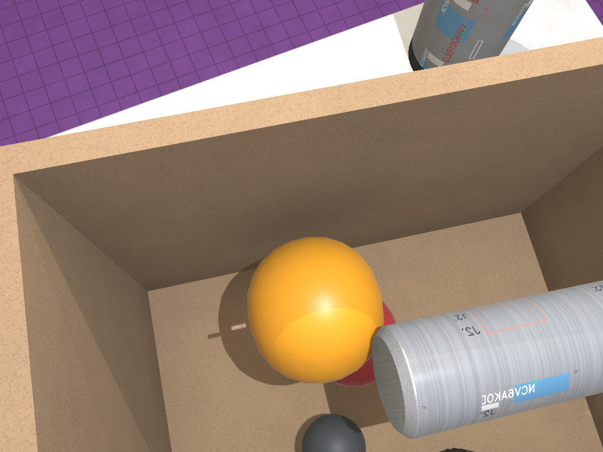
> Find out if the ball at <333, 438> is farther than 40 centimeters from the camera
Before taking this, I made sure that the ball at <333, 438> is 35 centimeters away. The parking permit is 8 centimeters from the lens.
No
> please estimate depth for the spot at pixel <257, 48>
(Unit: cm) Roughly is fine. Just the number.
117
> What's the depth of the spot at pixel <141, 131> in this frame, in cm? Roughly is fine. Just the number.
21
